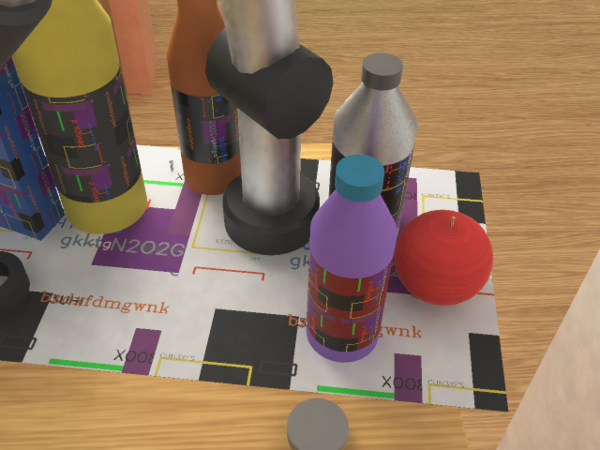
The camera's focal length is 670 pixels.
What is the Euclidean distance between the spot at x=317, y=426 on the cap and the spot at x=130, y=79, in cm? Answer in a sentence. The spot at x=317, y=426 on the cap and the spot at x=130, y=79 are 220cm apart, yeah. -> Between the spot at x=317, y=426 on the cap and the spot at x=130, y=79, the distance is 220cm.
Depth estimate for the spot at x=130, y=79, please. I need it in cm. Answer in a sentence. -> The range from the camera to the spot at x=130, y=79 is 252.9cm.
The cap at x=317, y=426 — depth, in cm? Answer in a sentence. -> The range from the camera to the cap at x=317, y=426 is 55.5cm.
